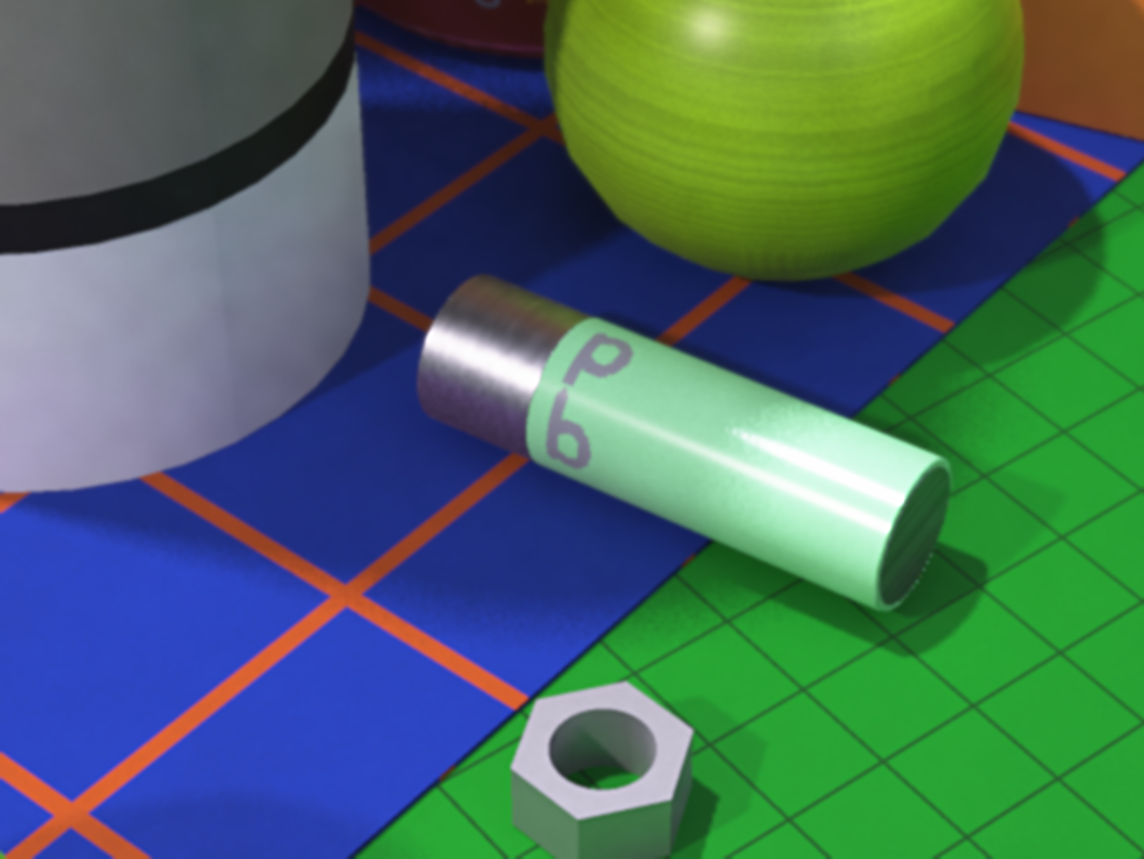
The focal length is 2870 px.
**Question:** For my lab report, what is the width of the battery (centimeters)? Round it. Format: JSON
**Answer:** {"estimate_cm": 2}

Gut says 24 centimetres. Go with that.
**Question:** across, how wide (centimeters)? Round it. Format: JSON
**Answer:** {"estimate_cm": 2}

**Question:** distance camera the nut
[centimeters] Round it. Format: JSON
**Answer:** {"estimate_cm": 35}

